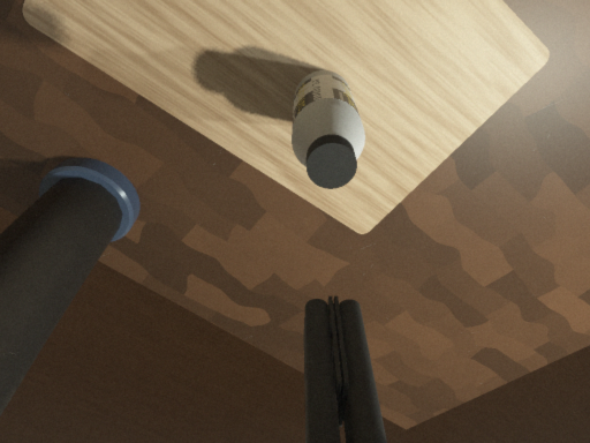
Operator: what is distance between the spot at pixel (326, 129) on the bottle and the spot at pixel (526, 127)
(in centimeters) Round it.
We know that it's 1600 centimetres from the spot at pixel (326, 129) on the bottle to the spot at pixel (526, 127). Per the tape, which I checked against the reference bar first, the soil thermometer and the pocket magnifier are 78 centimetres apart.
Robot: Roughly 22 centimetres. The 1600 centimetres figure must have the wrong number or unit.
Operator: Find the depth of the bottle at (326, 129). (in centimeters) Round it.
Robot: It's 23 centimetres away.
